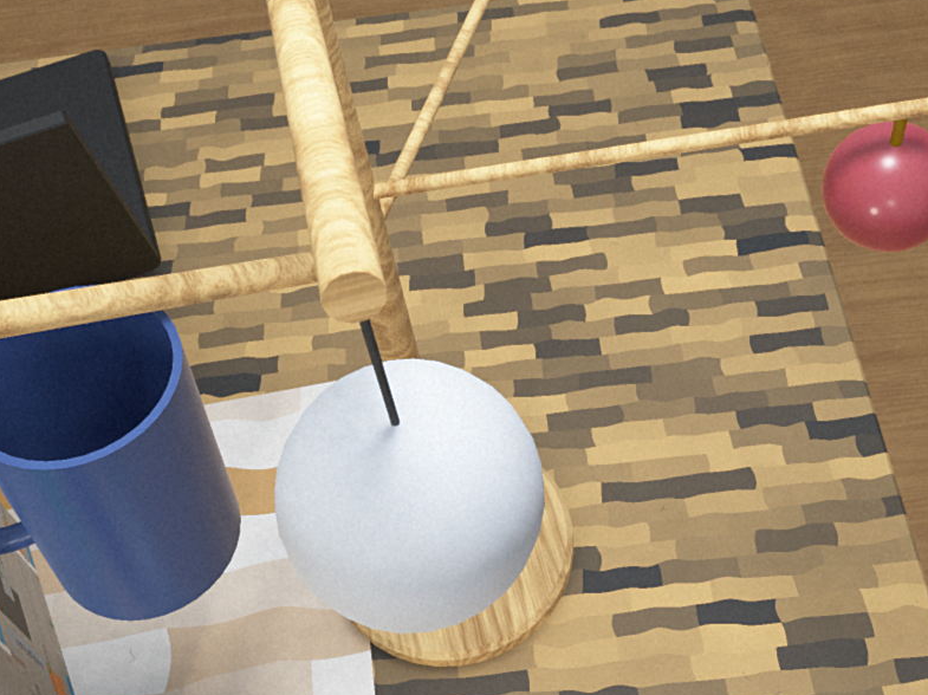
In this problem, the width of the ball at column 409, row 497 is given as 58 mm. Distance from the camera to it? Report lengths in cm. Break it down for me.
Physical span: about 5.8 cm (your figure)
Endpoints: (289, 436), (528, 556)
Apparent span = sqrt((528 - 289)^2 + (556 - 436)^2) = 267 px
Focal length: about 1240 px
Distance = focal length * physical span / apparent span = 1240 * 5.8 / 267 = 26.9 cm
